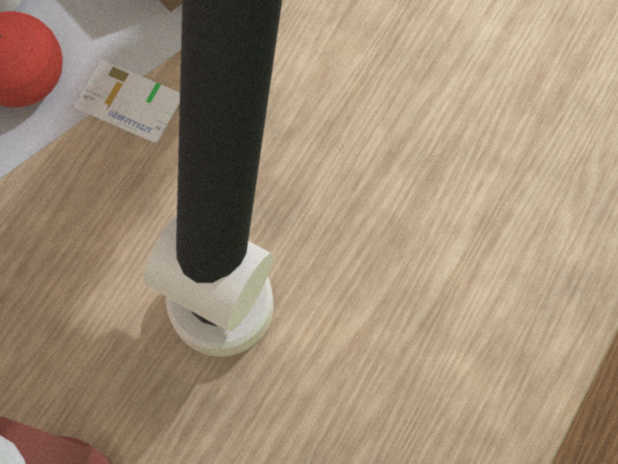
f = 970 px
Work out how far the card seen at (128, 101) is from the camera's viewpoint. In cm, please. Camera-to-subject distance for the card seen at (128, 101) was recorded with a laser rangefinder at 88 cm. The distance between the lens and the card seen at (128, 101) is 88 centimeters.
